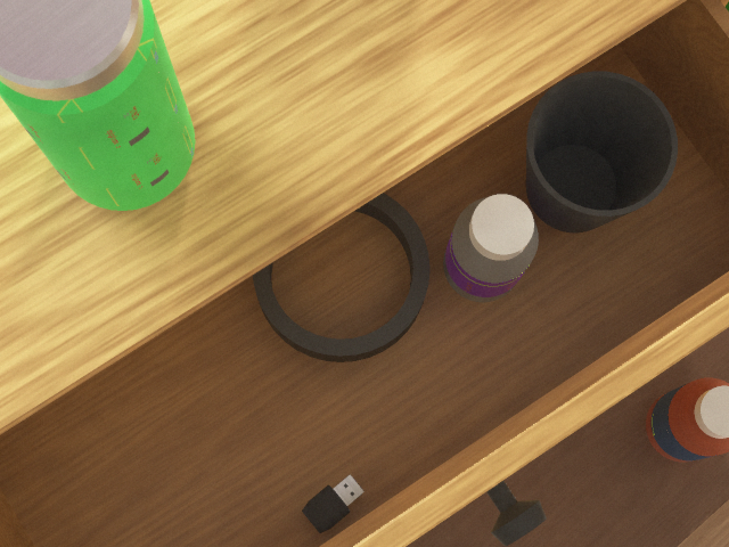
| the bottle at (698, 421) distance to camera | 29 inches |
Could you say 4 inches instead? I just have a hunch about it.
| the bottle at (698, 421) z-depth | 29 inches |
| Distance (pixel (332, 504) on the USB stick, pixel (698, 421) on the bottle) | 9 inches |
